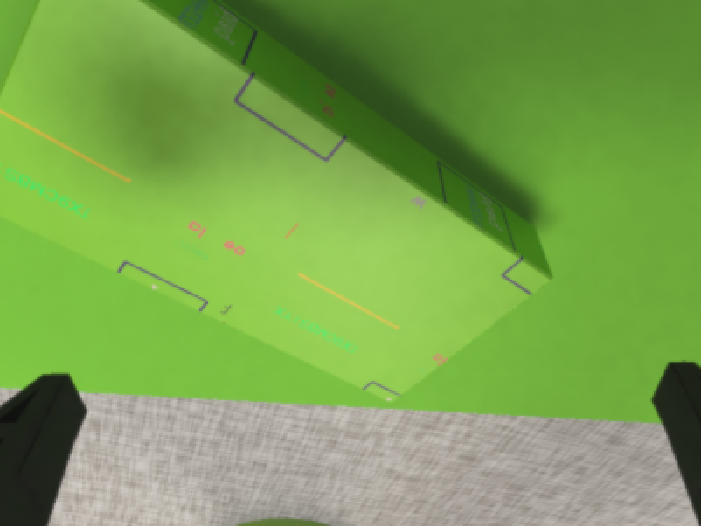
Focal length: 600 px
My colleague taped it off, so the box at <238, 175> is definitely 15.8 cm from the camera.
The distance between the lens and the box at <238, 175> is 15.8 cm.
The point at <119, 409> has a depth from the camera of 27.3 cm.
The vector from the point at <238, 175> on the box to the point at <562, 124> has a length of 9.6 cm.
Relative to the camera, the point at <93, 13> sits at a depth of 13.2 cm.
